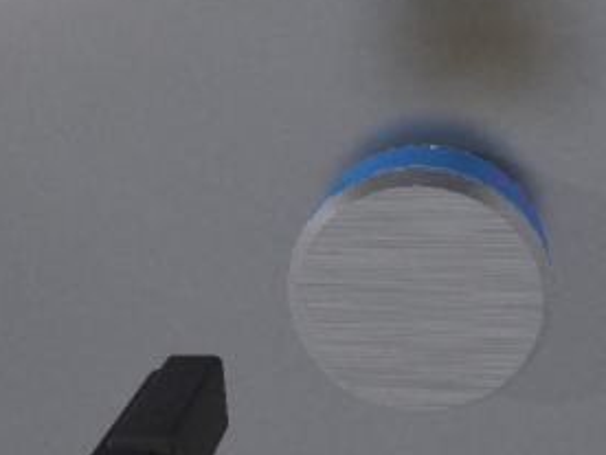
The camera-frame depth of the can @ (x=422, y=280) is 21.9 cm.
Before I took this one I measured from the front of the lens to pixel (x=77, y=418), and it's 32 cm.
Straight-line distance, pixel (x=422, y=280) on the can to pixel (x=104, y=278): 13 cm.
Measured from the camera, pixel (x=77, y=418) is 32 cm away.
